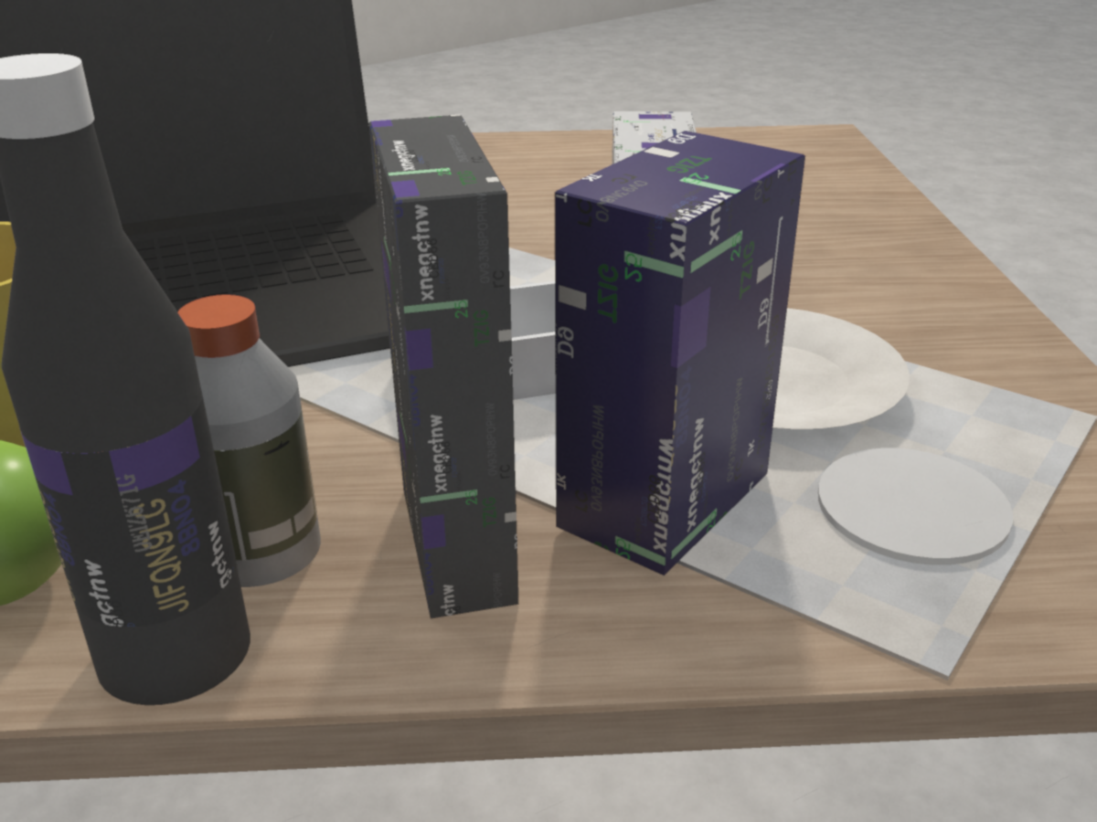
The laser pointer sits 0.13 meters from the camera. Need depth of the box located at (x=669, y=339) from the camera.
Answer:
0.41 meters
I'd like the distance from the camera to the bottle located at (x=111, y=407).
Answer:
0.344 meters
